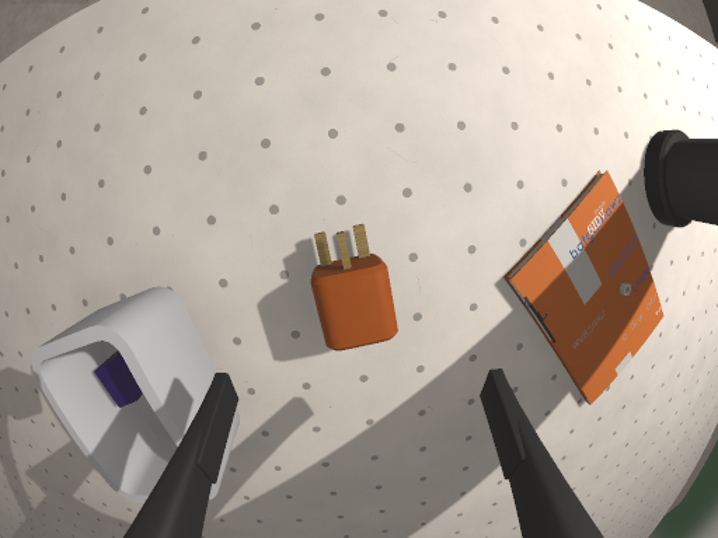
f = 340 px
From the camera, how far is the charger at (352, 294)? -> 0.164 meters
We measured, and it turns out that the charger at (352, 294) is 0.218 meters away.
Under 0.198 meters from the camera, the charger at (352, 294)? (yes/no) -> no
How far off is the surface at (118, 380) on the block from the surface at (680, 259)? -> 0.658 meters
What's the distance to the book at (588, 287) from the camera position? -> 0.282 meters
